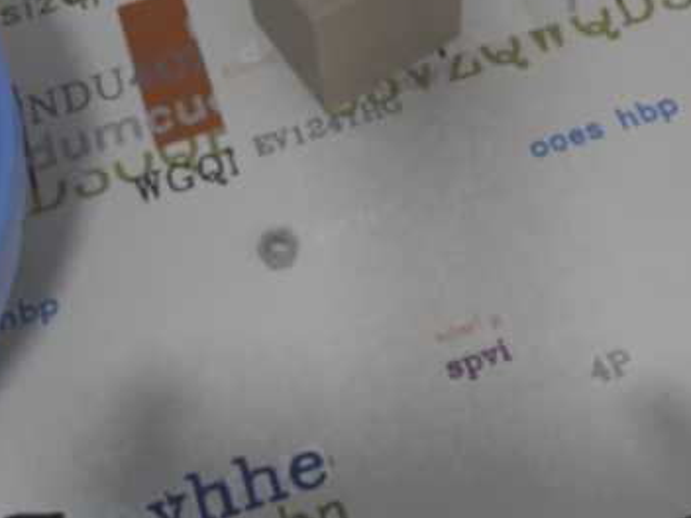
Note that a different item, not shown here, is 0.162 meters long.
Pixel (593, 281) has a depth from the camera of 0.229 meters.
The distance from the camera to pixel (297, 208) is 0.244 meters.
